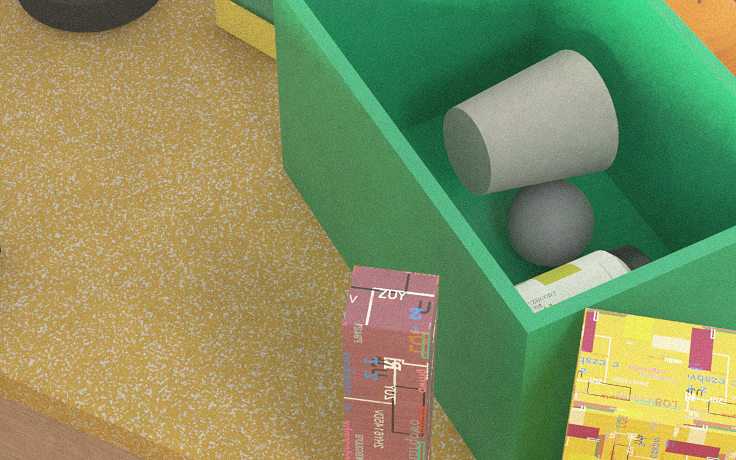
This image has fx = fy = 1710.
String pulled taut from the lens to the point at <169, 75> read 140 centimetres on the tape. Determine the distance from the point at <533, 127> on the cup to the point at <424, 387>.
25 centimetres
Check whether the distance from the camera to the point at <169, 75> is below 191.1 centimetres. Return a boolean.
true
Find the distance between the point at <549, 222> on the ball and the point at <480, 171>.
6.5 centimetres
